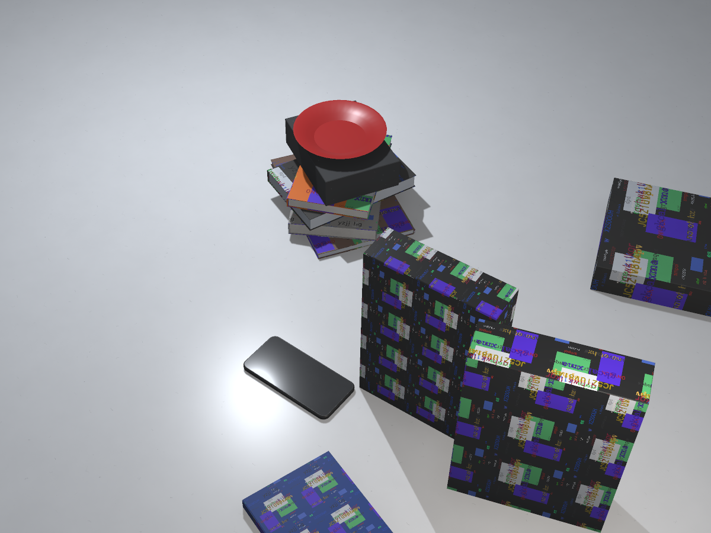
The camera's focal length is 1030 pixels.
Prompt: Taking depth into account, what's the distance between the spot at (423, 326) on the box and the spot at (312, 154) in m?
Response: ~0.43 m.

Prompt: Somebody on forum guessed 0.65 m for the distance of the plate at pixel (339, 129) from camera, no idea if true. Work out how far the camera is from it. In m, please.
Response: ~1.59 m.

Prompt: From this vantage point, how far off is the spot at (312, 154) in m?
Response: ~1.56 m.

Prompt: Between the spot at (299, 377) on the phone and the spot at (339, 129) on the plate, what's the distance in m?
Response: ~0.41 m.

